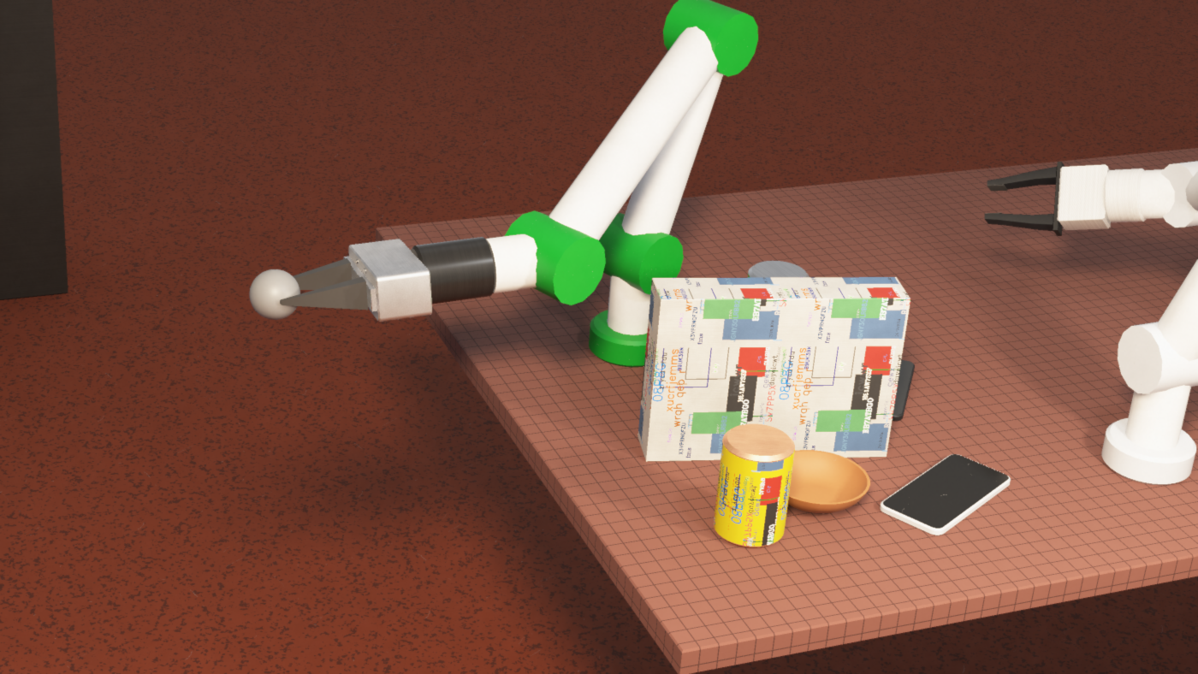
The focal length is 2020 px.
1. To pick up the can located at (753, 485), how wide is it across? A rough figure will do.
Roughly 7 cm
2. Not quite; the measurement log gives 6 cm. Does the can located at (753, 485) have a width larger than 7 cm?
No
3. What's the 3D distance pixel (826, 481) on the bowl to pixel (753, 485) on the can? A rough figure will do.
Roughly 15 cm
